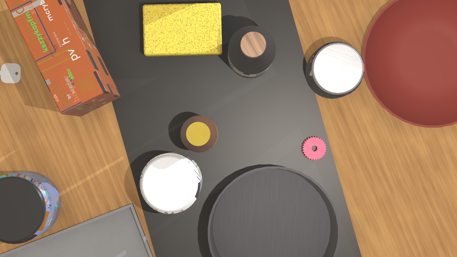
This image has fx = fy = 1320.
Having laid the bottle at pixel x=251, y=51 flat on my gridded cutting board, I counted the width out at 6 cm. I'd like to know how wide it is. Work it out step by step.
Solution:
Real size = 6.0 cm (your figure)
So the width is 6.0 cm.
